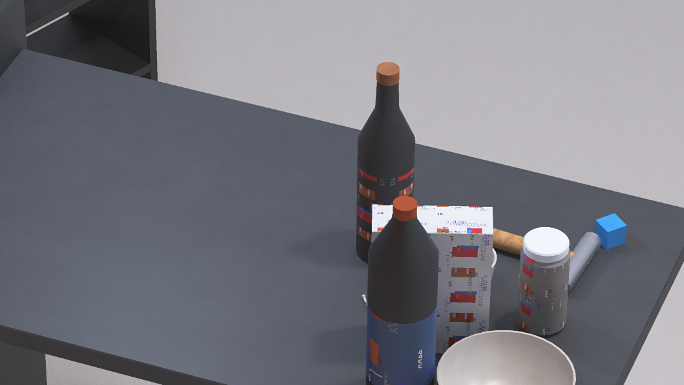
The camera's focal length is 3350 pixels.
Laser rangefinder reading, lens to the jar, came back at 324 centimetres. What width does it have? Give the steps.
Distance = 324.0 cm (given)
Endpoints: (519, 279), (567, 283)
Span in the image = √((567 − 519)² + (283 − 279)²) = 48 px
Actual span = distance × span in the image / focal length = 324.0 × 48 / 3350 = 4.6 cm
